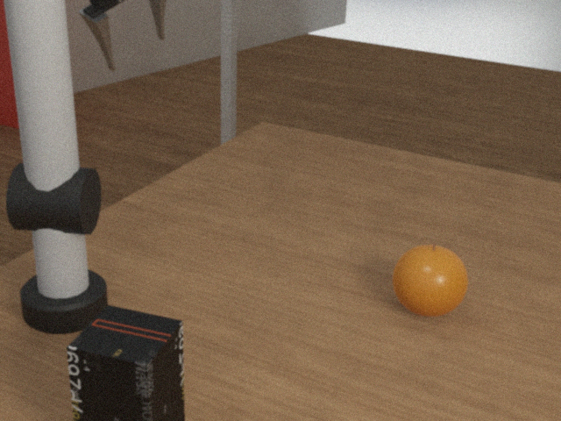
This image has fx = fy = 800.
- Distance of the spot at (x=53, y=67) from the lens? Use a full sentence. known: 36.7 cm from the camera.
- The distance from the camera to the spot at (x=53, y=67) is 36.7 cm.
